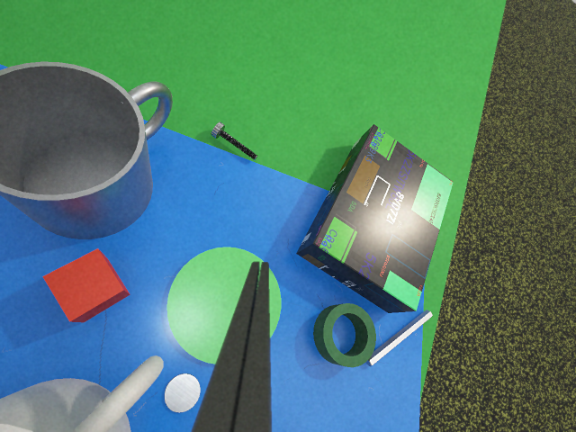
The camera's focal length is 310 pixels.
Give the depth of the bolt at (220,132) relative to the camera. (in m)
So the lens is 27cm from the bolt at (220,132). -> 0.27 m
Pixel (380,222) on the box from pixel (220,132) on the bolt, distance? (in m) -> roughly 0.16 m
